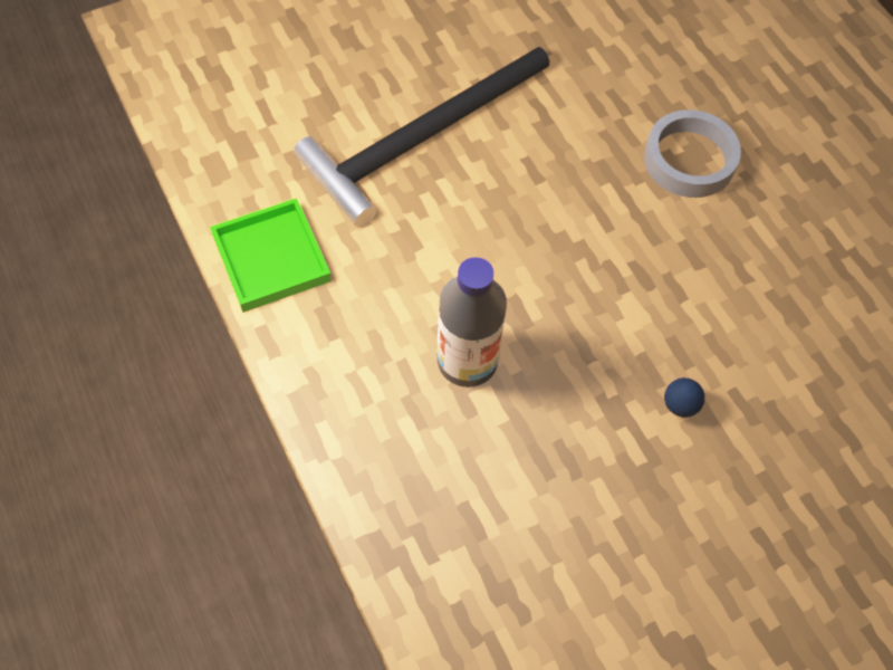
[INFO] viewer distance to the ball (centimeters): 97
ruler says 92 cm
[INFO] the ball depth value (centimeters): 92
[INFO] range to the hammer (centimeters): 106
